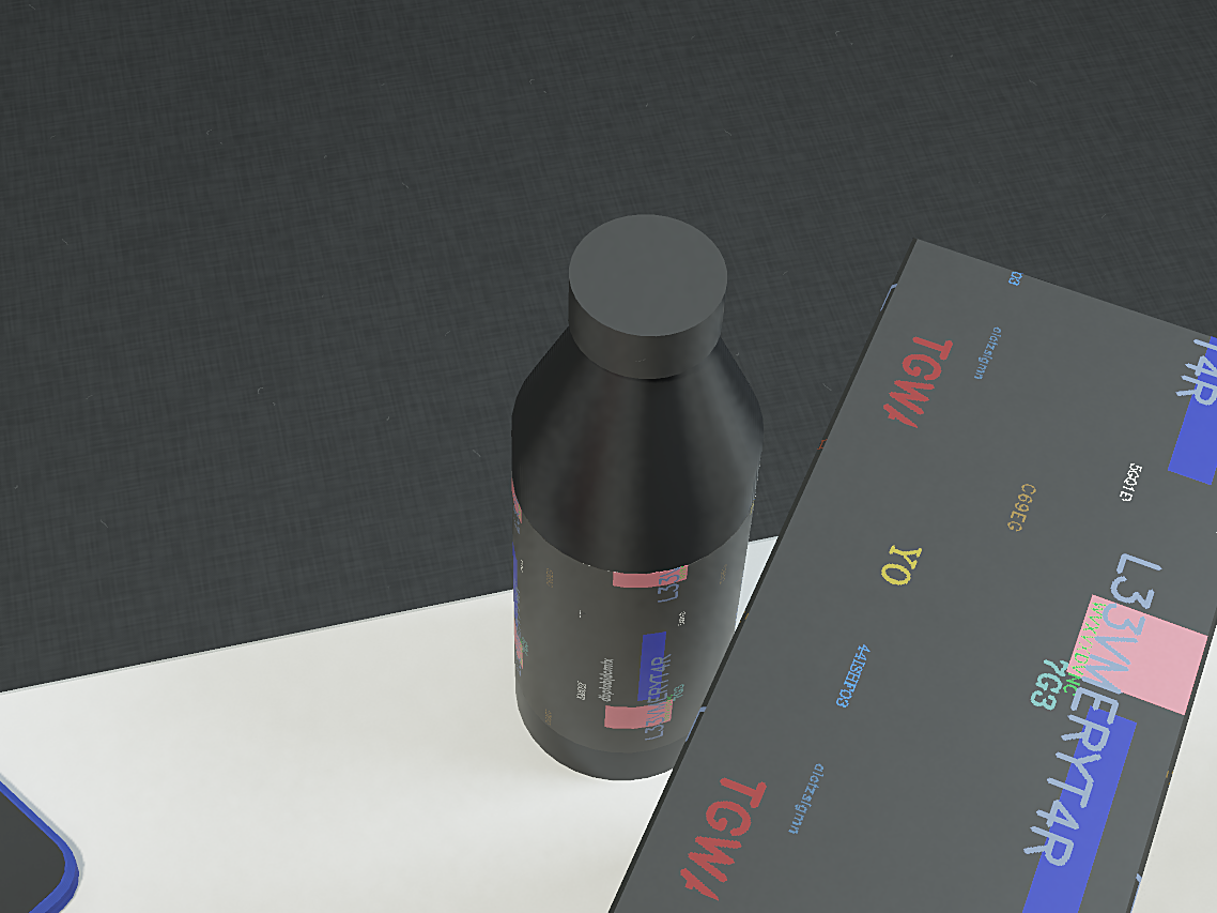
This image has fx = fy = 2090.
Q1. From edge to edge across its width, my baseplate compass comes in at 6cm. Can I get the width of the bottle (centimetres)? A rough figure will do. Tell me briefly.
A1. roughly 5cm

